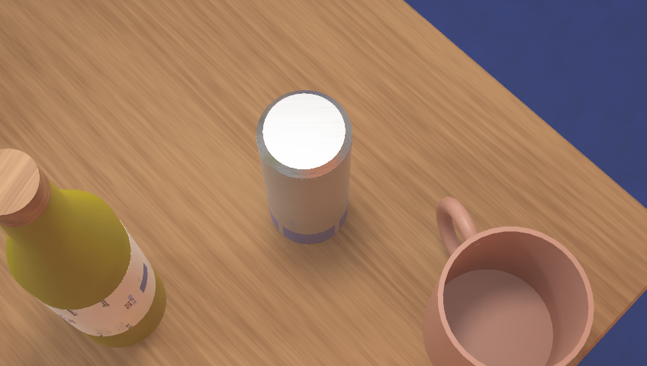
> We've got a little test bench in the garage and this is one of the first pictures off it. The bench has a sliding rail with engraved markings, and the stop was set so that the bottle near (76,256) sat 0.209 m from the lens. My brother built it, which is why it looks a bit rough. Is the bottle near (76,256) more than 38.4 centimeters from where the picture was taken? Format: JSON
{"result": false}
